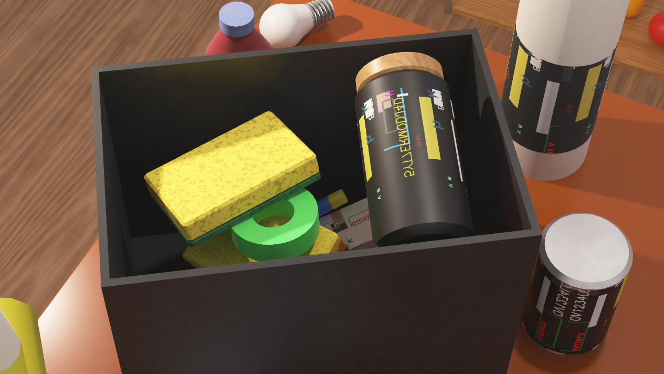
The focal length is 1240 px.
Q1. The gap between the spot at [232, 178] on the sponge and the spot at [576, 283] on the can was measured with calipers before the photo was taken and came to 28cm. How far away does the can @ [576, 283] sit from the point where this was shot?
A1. 96.6cm

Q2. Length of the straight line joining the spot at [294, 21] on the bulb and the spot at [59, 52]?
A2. 141.2cm

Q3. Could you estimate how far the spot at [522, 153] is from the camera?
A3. 114.6cm

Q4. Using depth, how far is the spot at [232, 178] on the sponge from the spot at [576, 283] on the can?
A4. 28cm

